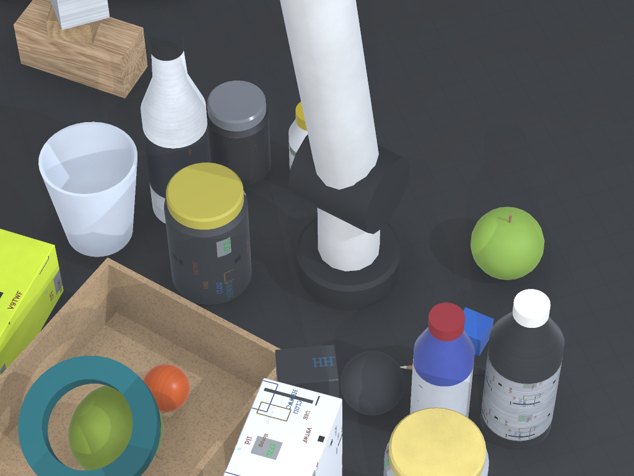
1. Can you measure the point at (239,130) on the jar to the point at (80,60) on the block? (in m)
0.22 m
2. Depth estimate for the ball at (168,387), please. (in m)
1.6 m
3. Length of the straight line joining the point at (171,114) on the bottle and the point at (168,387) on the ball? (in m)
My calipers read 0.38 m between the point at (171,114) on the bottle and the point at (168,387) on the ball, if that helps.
0.38 m
